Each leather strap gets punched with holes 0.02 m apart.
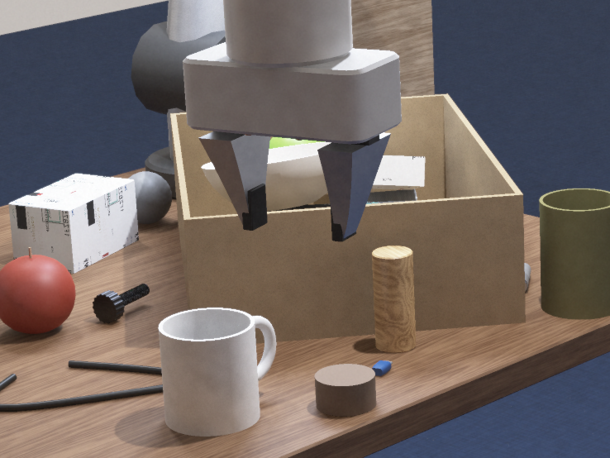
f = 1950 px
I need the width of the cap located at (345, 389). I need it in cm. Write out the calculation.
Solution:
Distance from the camera ≈ 157.1 cm
Opposite edges: (315, 390), (375, 390)
Span in pixels = 375 − 315 = 60 px
Actual span = distance from the camera × span in pixels / focal length = 157.1 × 60 / 1950 = 4.8 cm
